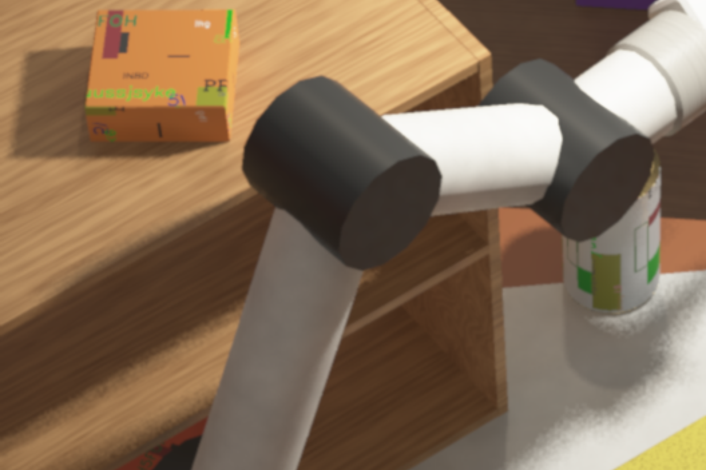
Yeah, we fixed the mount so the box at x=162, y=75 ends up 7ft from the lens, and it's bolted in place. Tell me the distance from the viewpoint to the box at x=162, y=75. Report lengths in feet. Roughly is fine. The answer is 7ft.
